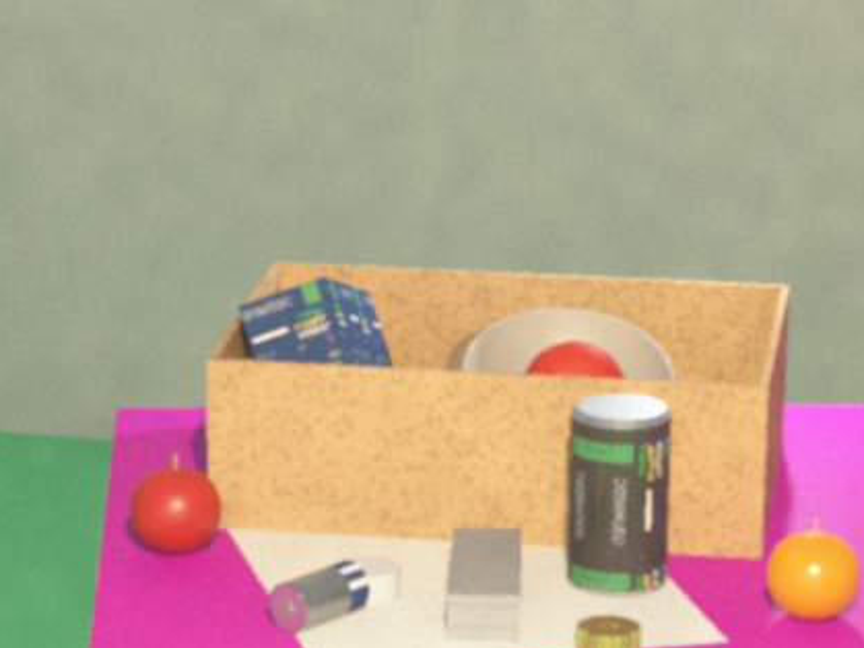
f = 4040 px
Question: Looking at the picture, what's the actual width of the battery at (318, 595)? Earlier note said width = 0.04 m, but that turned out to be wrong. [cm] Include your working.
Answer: Depth: about 258.9 cm
Edges: (310, 572), (327, 618)
Apparent size = sqrt((327 - 310)^2 + (618 - 572)^2) = 49 px
Real size = depth * apparent size / focal length = 258.9 * 49 / 4040 = 3.1 cm
